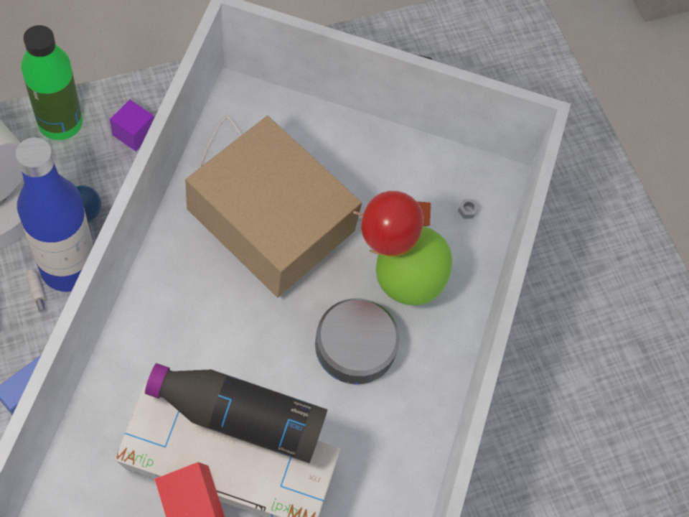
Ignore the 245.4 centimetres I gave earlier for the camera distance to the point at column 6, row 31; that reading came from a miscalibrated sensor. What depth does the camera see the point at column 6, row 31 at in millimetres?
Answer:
about 2292 millimetres
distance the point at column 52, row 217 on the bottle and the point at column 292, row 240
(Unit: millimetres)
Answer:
about 235 millimetres
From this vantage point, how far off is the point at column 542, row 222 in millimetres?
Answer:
about 1241 millimetres
